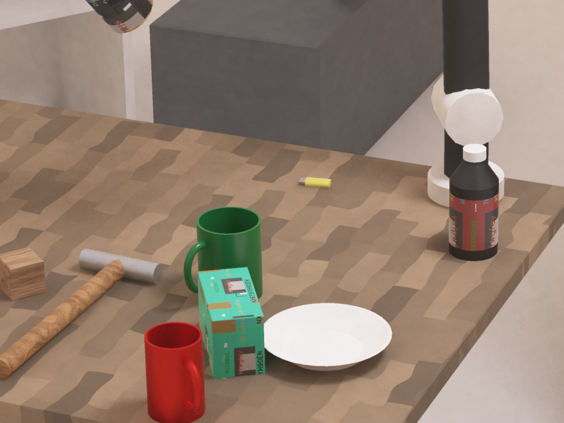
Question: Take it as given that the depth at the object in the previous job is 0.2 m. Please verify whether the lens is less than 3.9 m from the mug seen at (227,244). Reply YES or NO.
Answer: YES

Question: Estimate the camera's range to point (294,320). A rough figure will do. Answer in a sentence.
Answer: The camera is separated from point (294,320) by 3.2 m.

